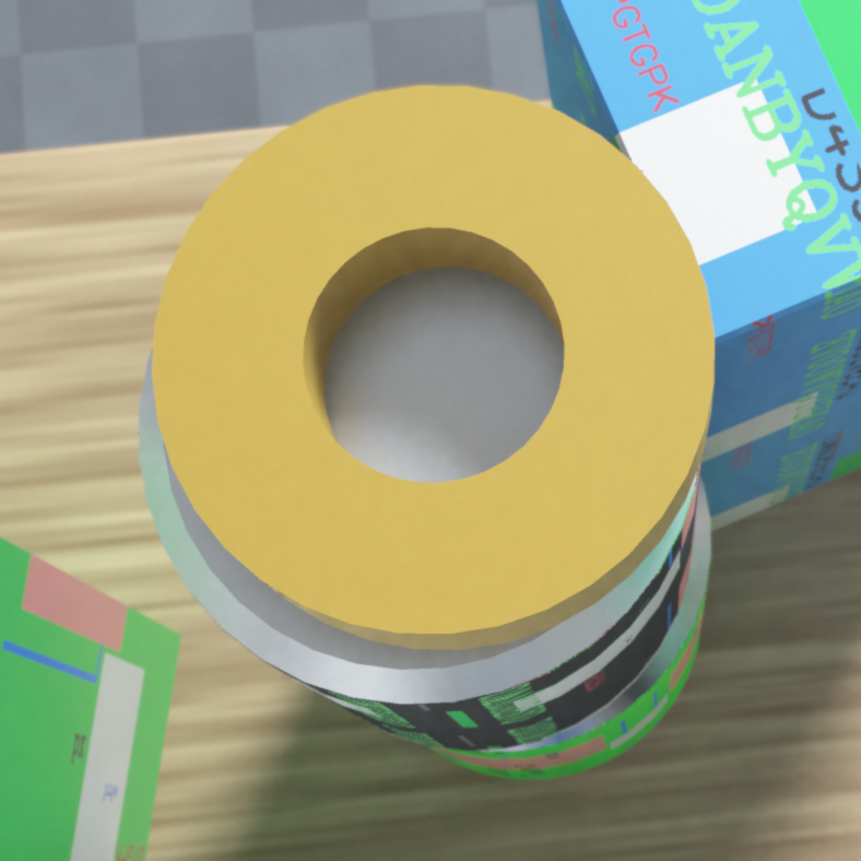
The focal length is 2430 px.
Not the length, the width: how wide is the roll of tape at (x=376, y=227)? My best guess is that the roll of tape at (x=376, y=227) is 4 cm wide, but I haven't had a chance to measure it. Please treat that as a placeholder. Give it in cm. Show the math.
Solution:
Distance from the camera: about 29.6 cm
Endpoints: (152, 367), (714, 367)
Size in the image = 714 - 152 = 562 px
True size = distance from the camera * size in the image / focal length = 29.6 * 562 / 2430 = 6.8 cm
